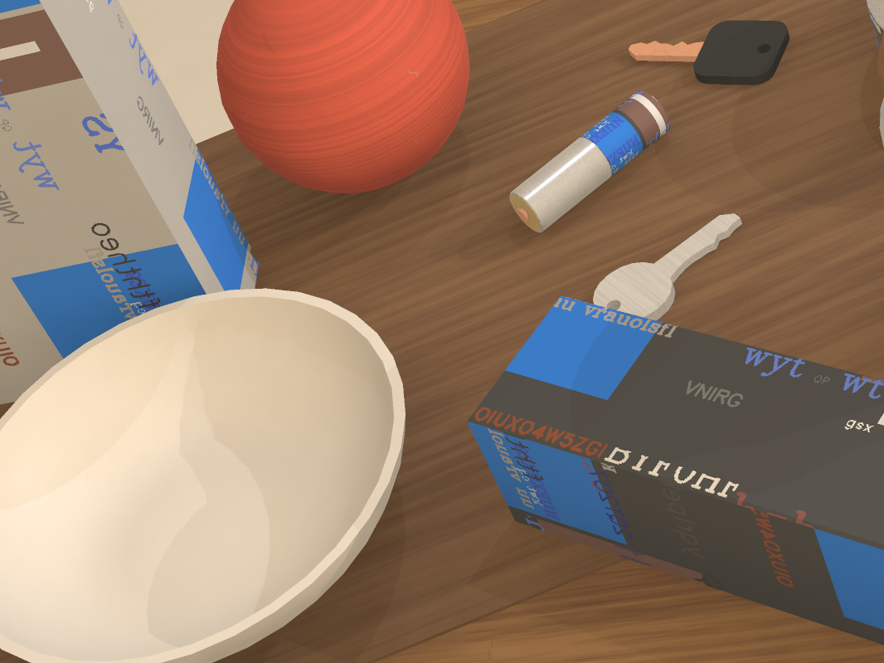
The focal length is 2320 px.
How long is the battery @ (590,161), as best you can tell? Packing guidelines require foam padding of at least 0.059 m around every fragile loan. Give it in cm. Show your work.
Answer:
Depth ≈ 65.7 cm
Edge pixels: (519, 217), (660, 104)
Size in the image = √((660 - 519)² + (217 - 104)²) = 181 px
Actual size = depth · size in the image / focal length = 65.7 · 181 / 2320 = 5.1 cm
